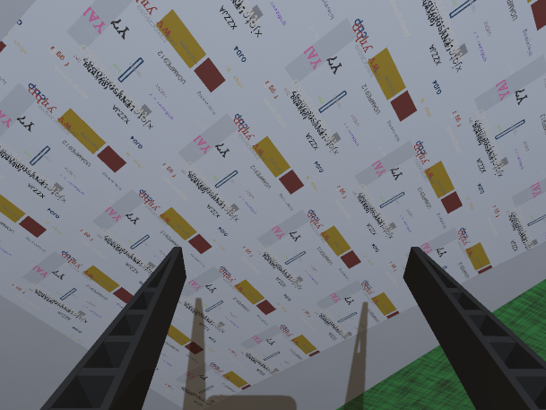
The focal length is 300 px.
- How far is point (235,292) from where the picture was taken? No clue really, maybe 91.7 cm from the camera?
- 16.2 cm
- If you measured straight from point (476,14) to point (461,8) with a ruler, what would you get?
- 0.6 cm
